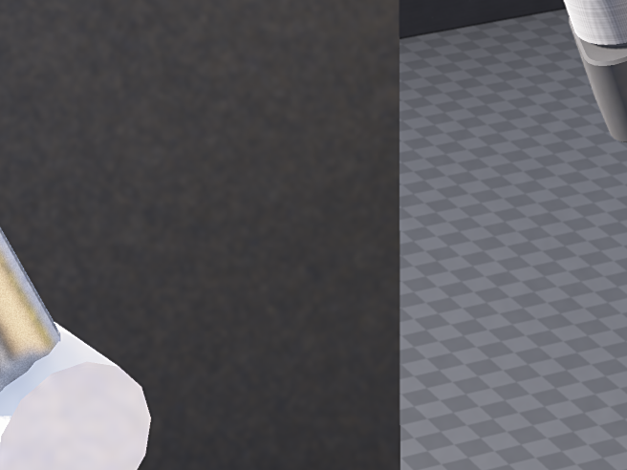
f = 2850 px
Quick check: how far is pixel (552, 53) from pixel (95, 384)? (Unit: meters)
Approximately 2.889 metres
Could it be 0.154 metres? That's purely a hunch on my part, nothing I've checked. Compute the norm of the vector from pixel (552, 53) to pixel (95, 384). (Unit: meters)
Approximately 2.889 metres
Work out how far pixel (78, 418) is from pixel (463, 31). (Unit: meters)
Approximately 2.963 metres
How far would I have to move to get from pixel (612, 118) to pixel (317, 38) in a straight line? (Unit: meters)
Approximately 0.23 metres
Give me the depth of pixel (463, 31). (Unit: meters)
Approximately 4.005 metres
